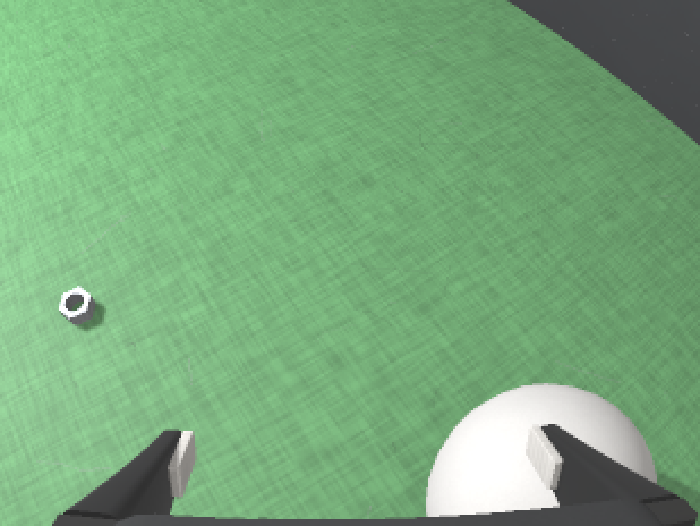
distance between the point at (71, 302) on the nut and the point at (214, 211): 7.3 centimeters
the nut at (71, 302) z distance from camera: 22.2 centimeters
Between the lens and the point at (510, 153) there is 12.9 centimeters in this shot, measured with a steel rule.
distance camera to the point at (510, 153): 12.9 centimeters
